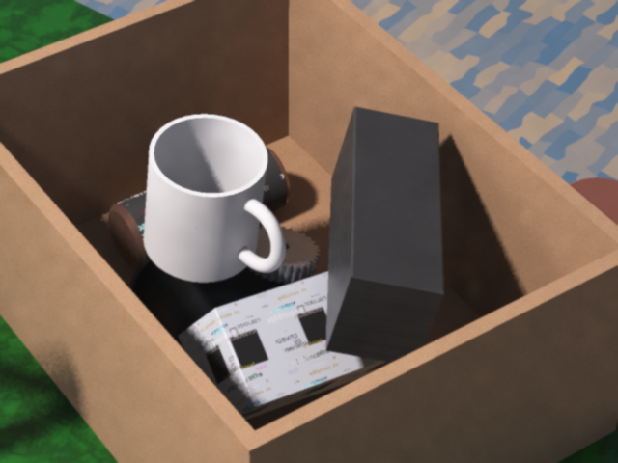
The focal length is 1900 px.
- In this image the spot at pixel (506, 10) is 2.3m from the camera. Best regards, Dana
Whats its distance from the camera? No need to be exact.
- That's 2.3m.
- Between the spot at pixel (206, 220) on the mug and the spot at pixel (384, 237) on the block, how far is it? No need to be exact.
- I get 0.1m.
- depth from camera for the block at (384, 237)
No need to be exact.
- The depth is 1m.
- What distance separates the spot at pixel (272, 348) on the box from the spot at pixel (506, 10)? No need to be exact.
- Straight line: 1.3m.
